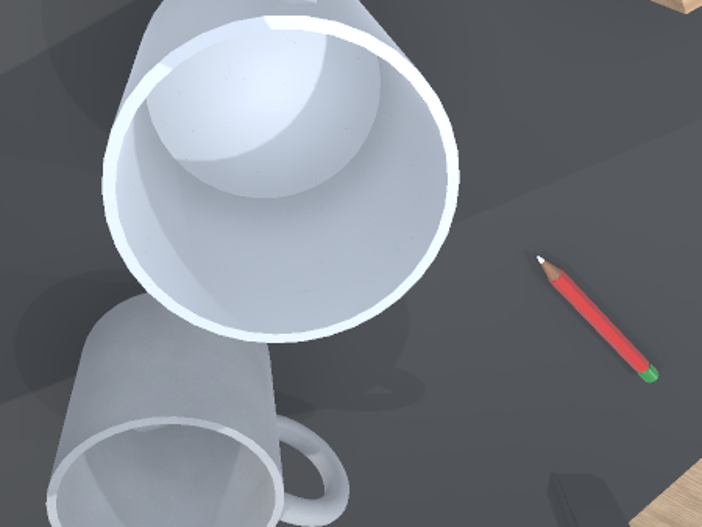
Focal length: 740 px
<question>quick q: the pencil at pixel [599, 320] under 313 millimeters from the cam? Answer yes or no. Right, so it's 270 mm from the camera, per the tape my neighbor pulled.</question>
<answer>Yes</answer>
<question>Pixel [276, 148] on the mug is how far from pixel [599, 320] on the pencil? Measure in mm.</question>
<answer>134 millimeters</answer>
